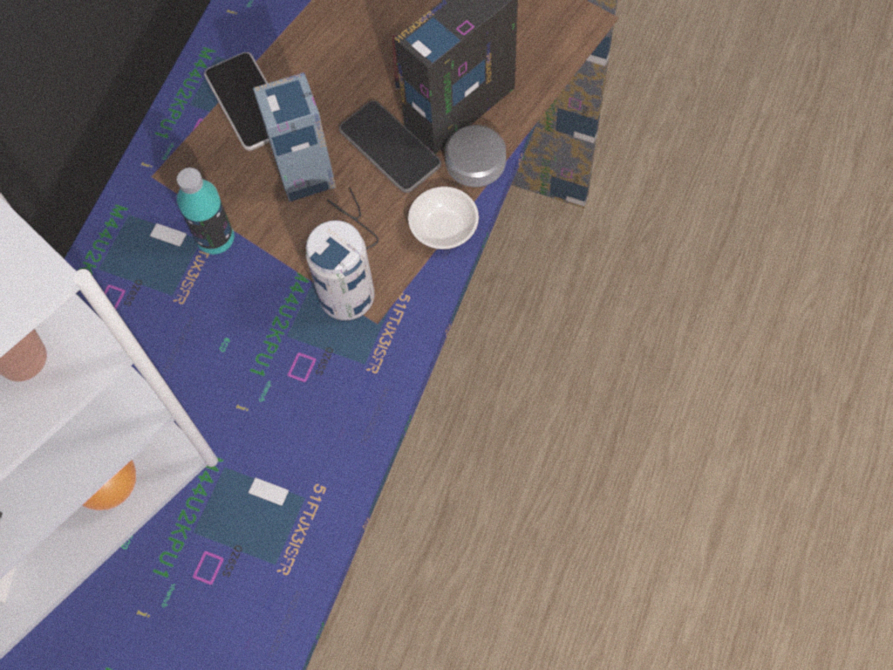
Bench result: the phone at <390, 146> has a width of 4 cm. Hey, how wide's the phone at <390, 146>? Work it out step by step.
True size ≈ 4.0 cm (as stated)
Answer: 4.0 cm
